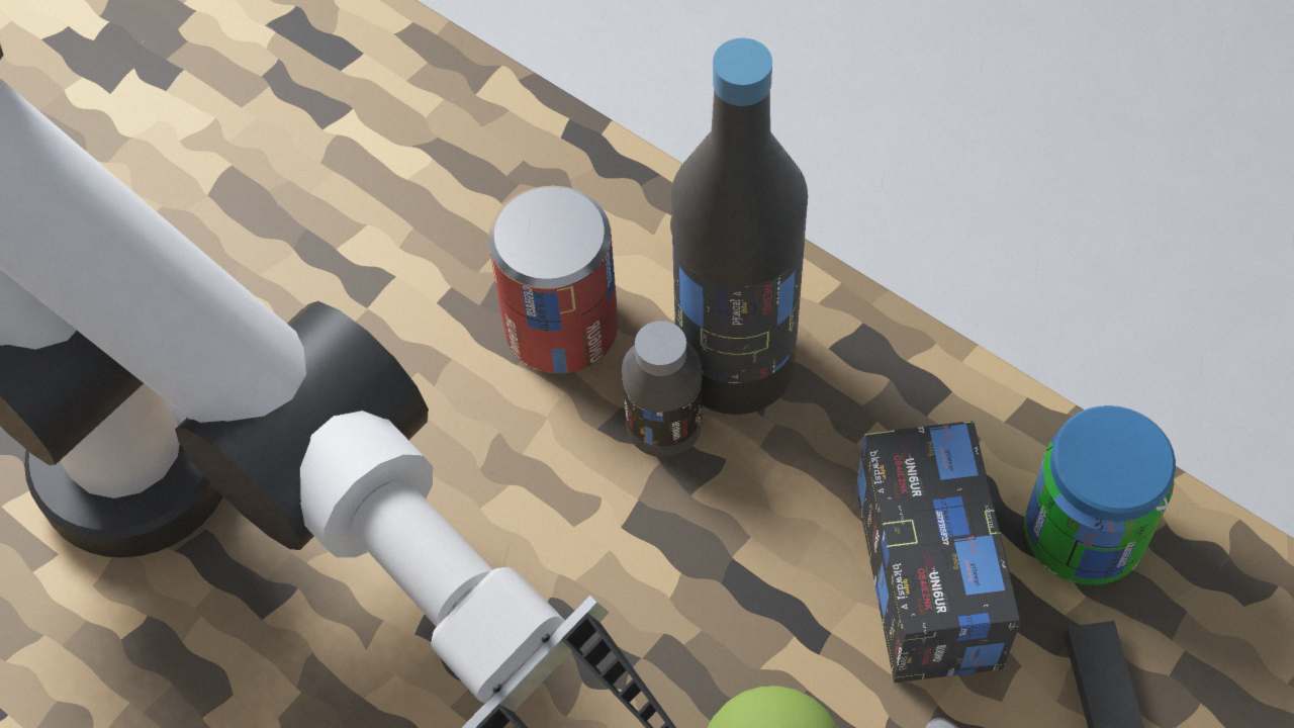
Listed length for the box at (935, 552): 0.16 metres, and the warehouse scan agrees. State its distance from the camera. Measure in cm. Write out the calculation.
Actual size = 16.0 cm (from the question)
Edge pixels: (913, 428), (961, 674)
Size in the image = sqrt((961 - 913)^2 + (674 - 428)^2) = 251 px
Focal length: about 1870 px
Depth = focal length * actual size / size in the image = 1870 * 16.0 / 251 = 119.2 cm
